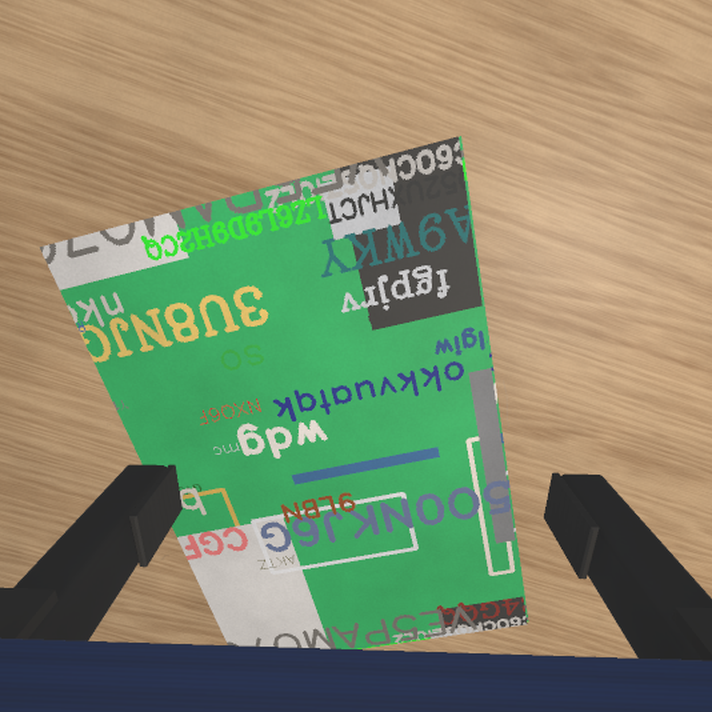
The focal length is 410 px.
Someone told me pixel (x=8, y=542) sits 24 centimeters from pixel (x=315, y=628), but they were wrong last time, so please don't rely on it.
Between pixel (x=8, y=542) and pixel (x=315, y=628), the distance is 14.3 centimeters.
